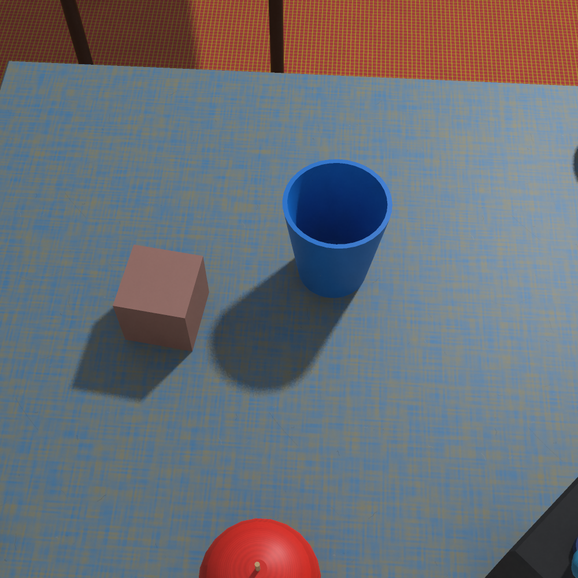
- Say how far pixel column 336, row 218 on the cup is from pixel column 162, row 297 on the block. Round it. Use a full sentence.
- The distance from pixel column 336, row 218 on the cup to pixel column 162, row 297 on the block is 13 cm.
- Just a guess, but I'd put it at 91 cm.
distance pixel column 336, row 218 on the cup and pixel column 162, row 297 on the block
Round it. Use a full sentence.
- Pixel column 336, row 218 on the cup and pixel column 162, row 297 on the block are 13 cm apart.
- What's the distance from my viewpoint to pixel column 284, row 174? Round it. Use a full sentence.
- Along the camera's viewing axis, pixel column 284, row 174 is 63 cm out.
